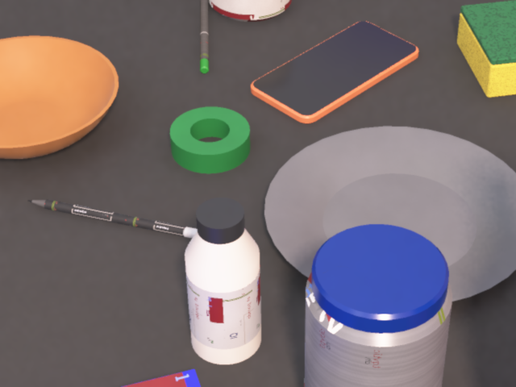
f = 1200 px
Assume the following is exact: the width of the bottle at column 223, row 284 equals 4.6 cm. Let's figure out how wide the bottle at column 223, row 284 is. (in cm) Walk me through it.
Real size ~ 4.6 cm (from the question)
So the width is 4.6 cm.
